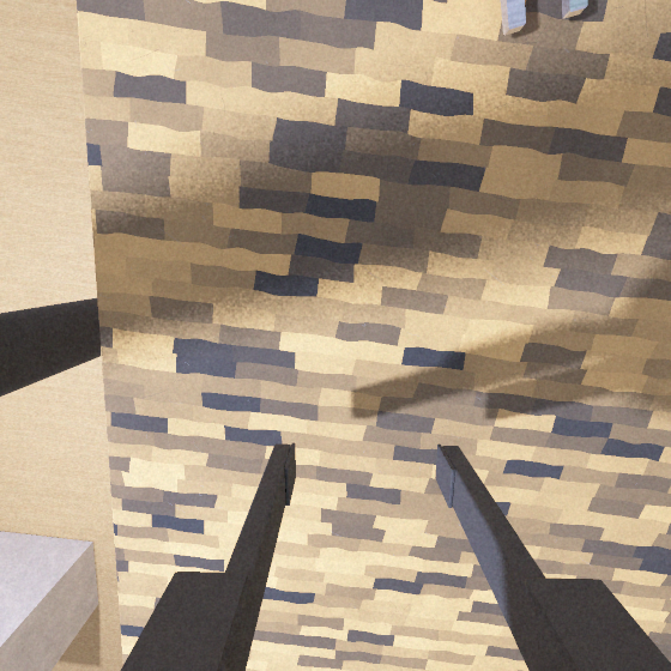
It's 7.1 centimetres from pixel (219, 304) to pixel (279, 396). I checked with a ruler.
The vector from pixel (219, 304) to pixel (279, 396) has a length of 7.1 centimetres.
